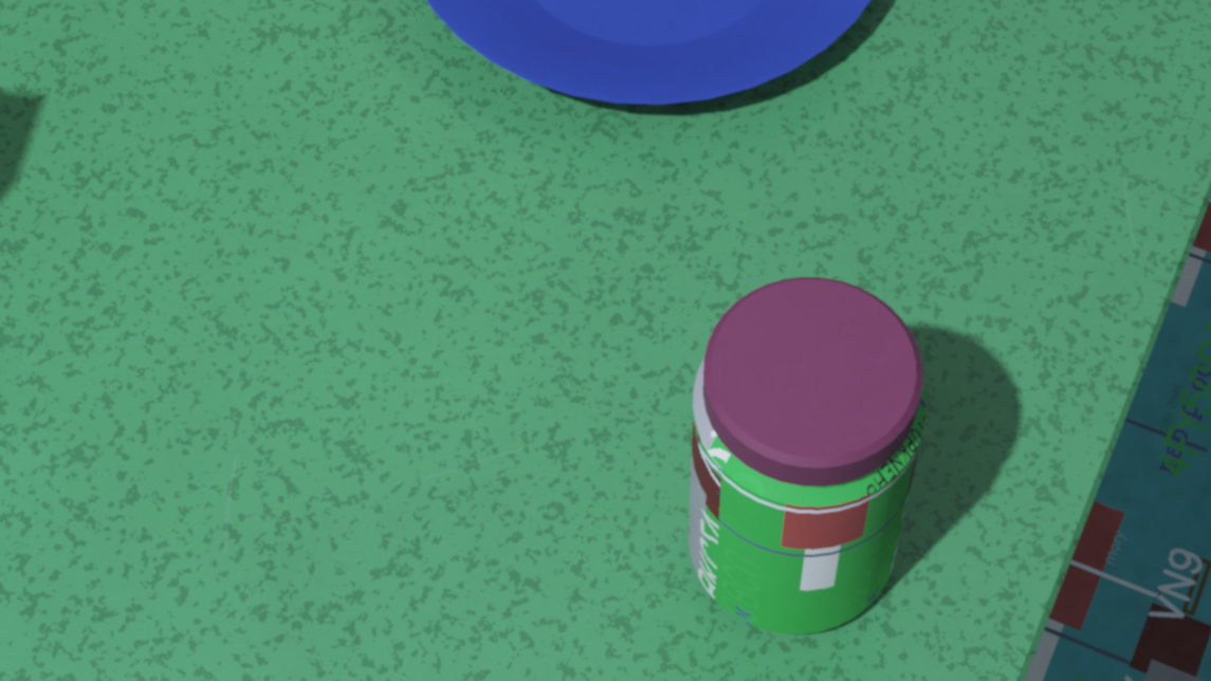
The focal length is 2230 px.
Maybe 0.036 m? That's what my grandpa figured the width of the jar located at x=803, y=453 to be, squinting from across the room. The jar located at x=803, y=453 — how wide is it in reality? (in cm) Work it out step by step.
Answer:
Distance from the camera ~ 61.7 cm
Edge pixels: (692, 451), (916, 459)
Apparent span = sqrt((916 - 692)**2 + (459 - 451)**2) = 224 px
True span = distance from the camera * apparent span / focal length = 61.7 * 224 / 2230 = 6.2 cm
